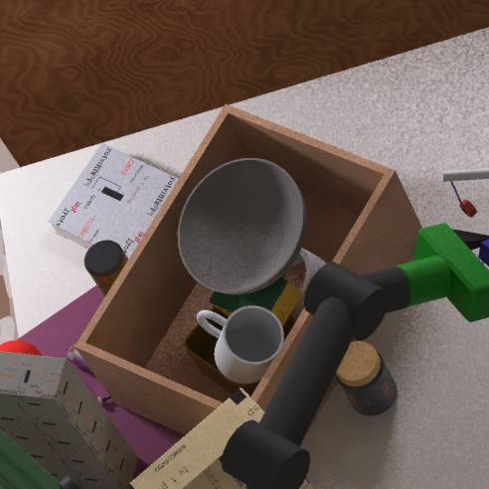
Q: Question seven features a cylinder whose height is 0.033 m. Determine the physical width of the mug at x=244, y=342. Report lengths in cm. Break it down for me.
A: Depth ≈ 399.9 cm
Edges: (214, 348), (283, 341)
Size in the image = √((283 - 214)² + (348 - 341)²) = 69 px
Focal length ≈ 3220 px
True size = depth × size in the image / focal length = 399.9 × 69 / 3220 = 8.6 cm
